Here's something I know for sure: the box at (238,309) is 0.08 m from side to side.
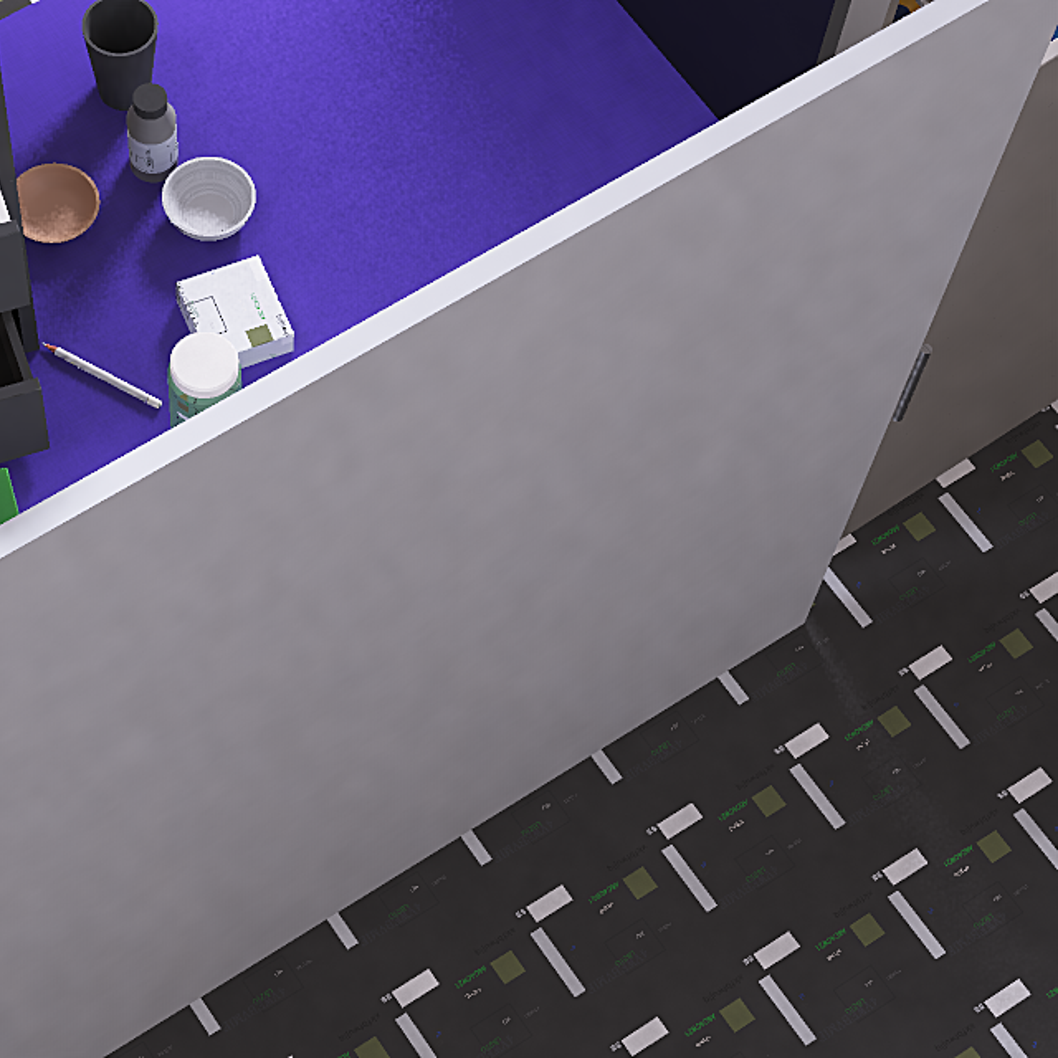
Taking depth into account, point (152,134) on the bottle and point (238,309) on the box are 0.17 m apart.
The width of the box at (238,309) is 0.08 m.
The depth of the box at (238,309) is 2.42 m.
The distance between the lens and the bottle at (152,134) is 2.45 m.
